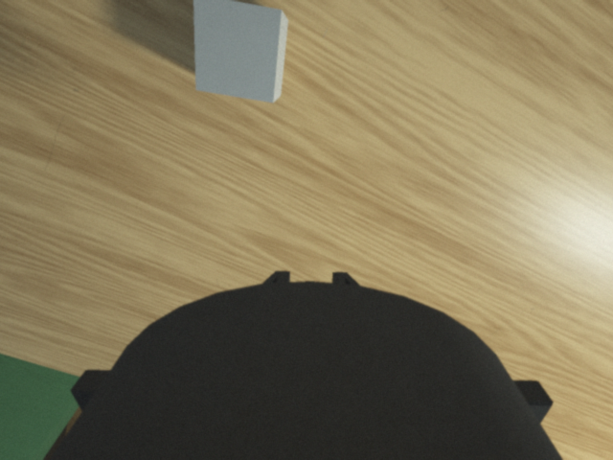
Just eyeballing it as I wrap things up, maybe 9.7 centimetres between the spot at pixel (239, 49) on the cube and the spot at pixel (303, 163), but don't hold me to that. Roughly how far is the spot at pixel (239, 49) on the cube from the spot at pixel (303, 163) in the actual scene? 7.6 centimetres
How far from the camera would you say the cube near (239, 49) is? 13.2 centimetres
